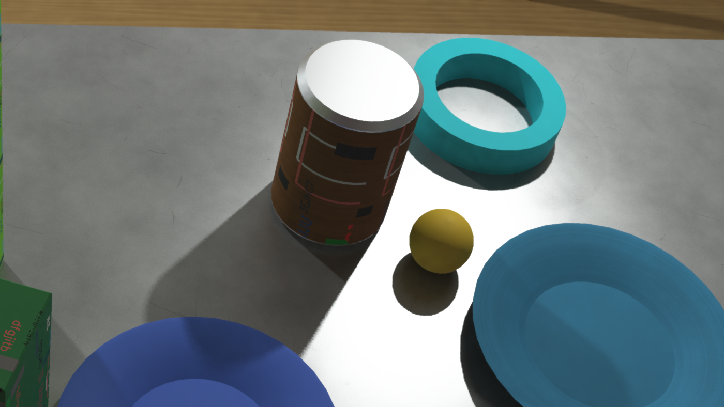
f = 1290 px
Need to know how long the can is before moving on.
It measures roughly 126 millimetres.
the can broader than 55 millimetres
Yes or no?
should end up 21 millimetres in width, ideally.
yes
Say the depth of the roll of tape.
914 millimetres.
